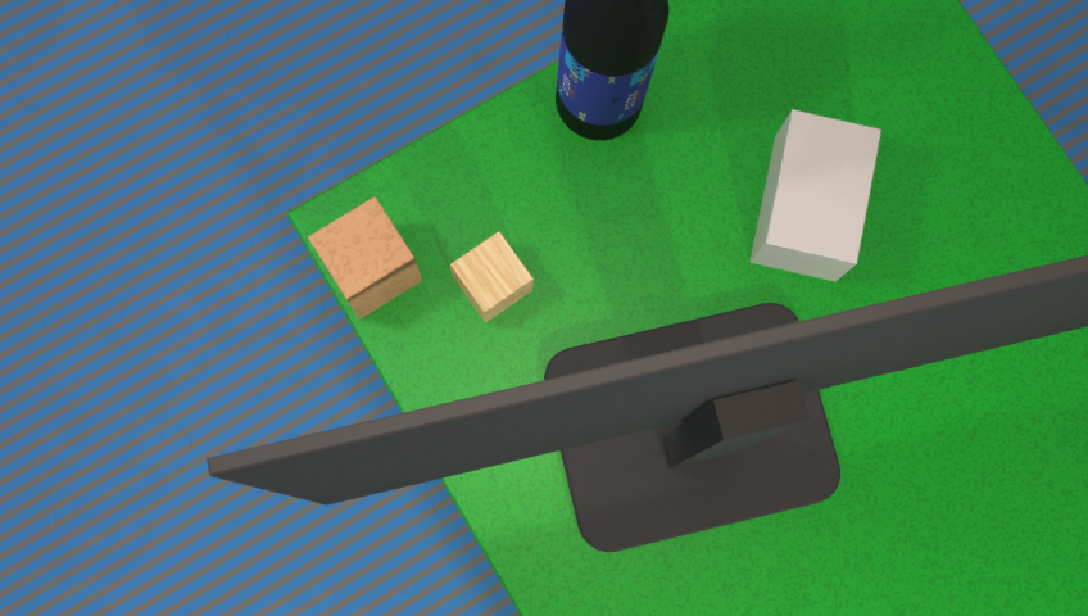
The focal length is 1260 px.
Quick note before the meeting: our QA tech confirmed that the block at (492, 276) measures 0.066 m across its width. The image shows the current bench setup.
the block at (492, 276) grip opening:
0.066 m
